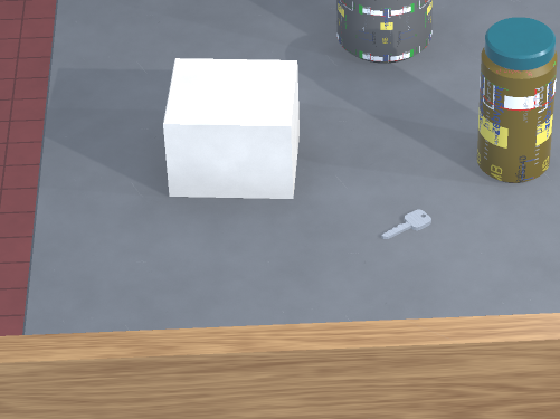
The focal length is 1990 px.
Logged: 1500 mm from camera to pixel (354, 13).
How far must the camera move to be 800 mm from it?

700 mm

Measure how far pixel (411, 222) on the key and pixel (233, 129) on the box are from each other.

140 mm

